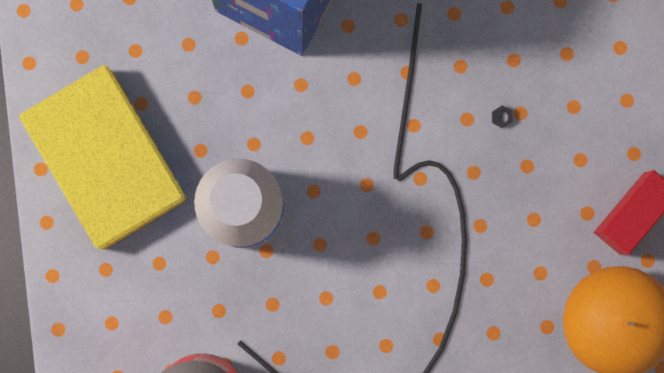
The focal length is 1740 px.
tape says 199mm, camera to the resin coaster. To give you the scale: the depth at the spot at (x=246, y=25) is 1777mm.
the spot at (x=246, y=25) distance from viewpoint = 1777mm
